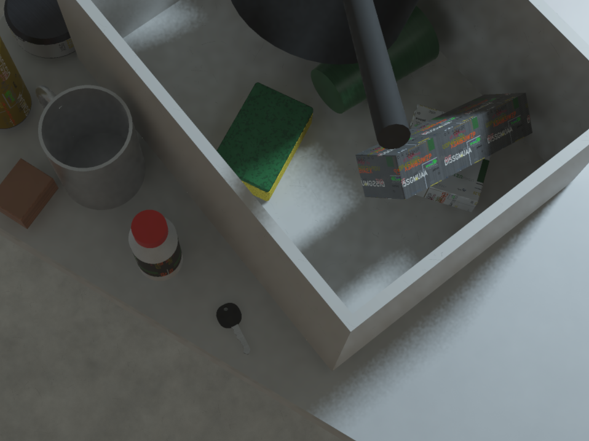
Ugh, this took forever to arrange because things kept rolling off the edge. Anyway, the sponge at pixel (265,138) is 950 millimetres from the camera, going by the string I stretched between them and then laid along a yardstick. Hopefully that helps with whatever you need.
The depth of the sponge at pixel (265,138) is 950 millimetres.
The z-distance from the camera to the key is 925 millimetres.
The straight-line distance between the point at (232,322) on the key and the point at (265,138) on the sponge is 193 millimetres.
